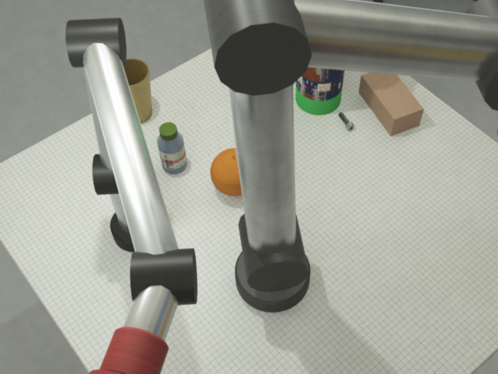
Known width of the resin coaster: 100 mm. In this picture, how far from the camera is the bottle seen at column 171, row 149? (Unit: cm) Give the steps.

Physical size ≈ 4.3 cm
Edges: (159, 150), (184, 145)
Size in pixels = √((184 − 159)² + (150 − 145)²) = 25 px
Focal length ≈ 670 px
Distance from the camera = focal length × physical size ÷ size in pixels = 670 × 4.3 ÷ 25 = 115.2 cm
